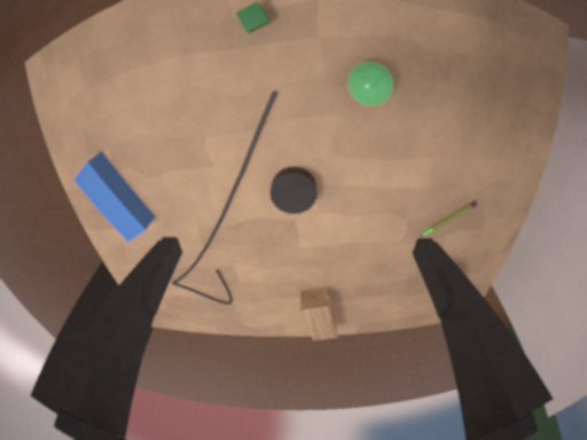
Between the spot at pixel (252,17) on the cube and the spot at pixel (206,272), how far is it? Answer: They're about 0.356 meters apart.
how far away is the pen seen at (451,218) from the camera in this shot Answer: Approximately 0.316 meters.
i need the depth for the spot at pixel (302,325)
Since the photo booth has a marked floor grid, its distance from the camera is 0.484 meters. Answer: 0.484 meters.
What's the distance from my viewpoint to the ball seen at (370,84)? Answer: Depth: 0.196 meters.
